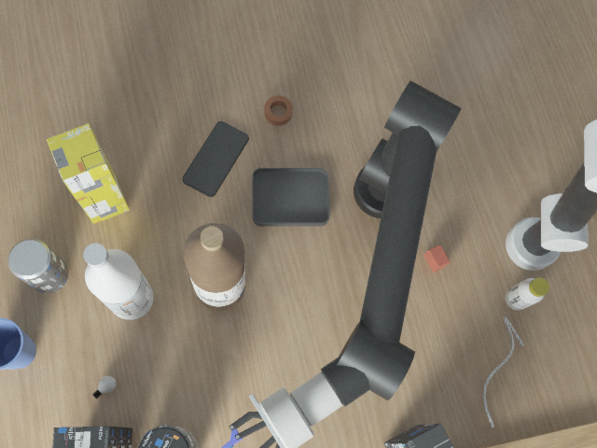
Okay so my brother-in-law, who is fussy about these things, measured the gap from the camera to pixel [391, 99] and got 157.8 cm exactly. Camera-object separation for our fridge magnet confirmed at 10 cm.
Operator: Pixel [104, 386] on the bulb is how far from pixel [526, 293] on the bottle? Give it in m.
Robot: 0.839 m
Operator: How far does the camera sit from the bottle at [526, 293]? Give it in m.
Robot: 1.363 m
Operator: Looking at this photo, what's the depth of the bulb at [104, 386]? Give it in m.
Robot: 1.319 m
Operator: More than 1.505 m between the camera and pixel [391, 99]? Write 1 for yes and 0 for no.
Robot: 1
